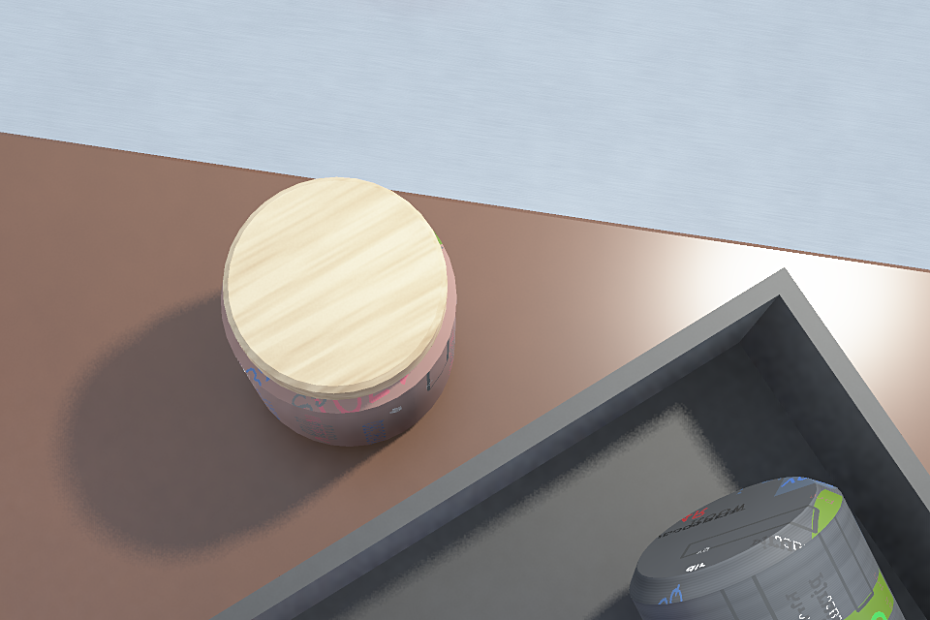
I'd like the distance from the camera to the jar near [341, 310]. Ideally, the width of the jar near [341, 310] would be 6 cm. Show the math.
True span: about 7.8 cm
Endpoints: (221, 307), (456, 315)
Apparent span = sqrt((456 - 221)^2 + (315 - 307)^2) = 235 px
Focal length: about 1500 px
Depth = focal length * true span / apparent span = 1500 * 7.8 / 235 = 49.8 cm
